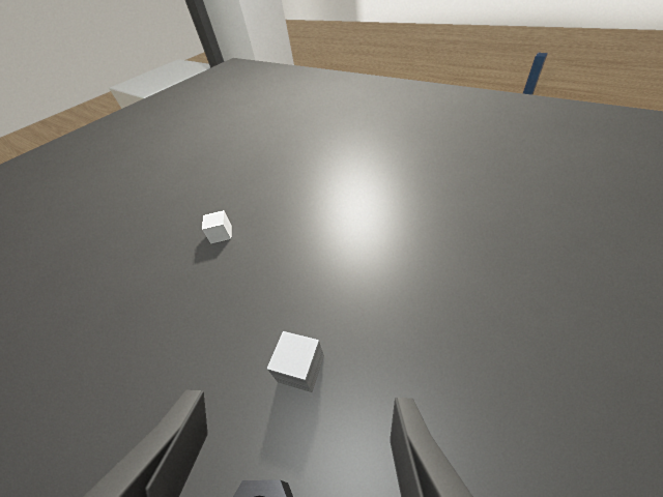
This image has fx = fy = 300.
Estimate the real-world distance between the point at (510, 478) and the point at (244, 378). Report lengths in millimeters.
184
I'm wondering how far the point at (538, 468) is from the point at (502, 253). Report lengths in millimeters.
168
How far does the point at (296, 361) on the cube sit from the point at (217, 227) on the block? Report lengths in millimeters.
184
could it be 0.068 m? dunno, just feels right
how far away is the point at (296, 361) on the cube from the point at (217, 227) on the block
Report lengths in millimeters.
184
